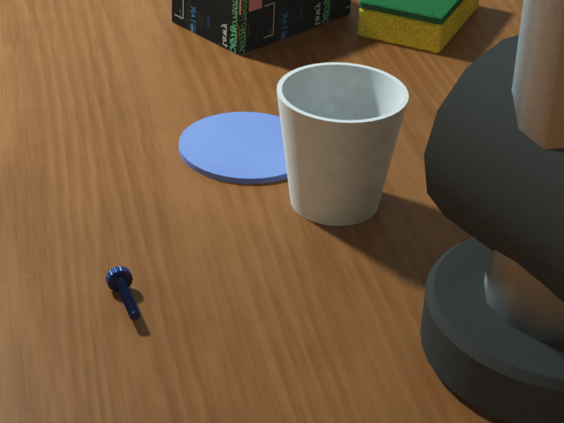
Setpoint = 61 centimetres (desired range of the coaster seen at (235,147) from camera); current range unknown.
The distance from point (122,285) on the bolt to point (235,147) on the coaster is 18 centimetres.
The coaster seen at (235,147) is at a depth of 85 centimetres.
